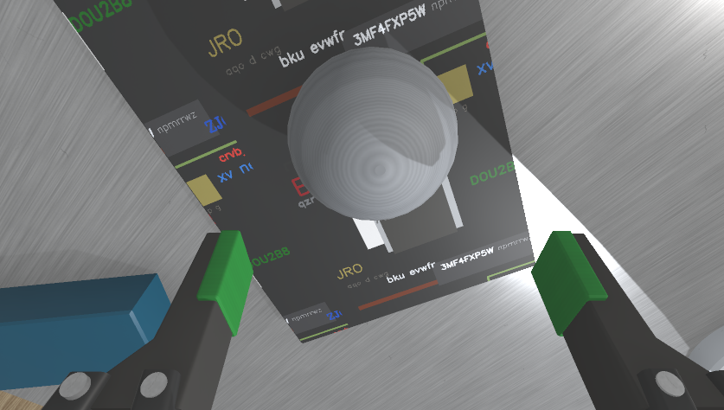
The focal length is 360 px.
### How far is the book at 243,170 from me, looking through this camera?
I'd say 0.186 metres.

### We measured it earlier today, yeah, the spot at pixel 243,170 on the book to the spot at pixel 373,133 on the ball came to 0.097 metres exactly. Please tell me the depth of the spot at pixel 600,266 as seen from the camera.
Depth: 0.093 metres.

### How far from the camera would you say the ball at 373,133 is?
0.113 metres from the camera.

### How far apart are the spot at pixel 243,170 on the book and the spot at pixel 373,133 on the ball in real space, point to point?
Using the given value, 0.097 metres.

